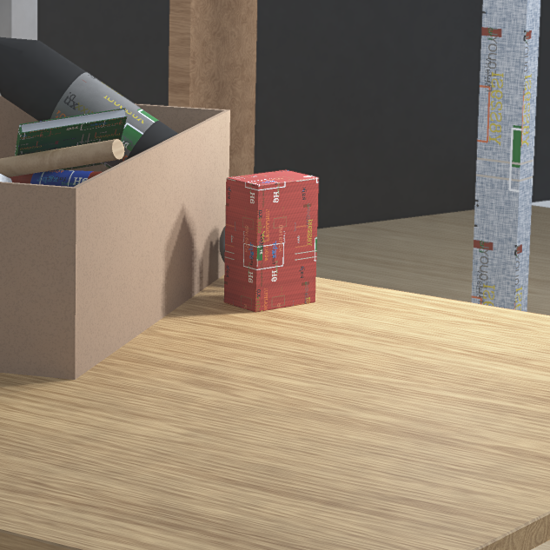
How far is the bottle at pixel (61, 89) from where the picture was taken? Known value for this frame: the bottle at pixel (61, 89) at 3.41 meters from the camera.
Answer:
According to the information above, 3.41 meters.
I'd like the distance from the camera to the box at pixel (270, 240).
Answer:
It's 3.31 meters away.
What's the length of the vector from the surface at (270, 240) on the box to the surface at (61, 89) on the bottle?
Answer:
I get 0.34 meters.
